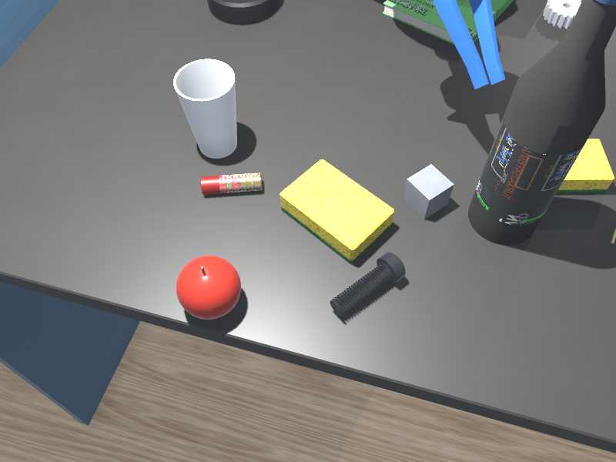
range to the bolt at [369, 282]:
572mm
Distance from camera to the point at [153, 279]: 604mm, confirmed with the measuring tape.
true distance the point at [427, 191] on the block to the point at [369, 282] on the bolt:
127mm
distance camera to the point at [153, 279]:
604mm
